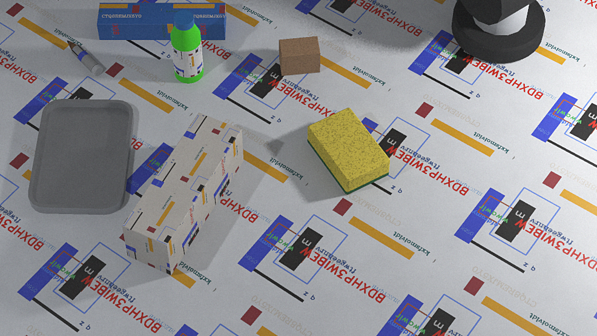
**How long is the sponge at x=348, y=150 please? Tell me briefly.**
About 0.4 feet, I think.

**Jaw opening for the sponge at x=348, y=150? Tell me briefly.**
Around 0.3 feet across.

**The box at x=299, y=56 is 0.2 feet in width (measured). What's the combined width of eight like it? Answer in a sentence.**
That comes to 1.6 feet.

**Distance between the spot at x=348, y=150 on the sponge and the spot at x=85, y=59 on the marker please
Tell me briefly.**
1.4 feet

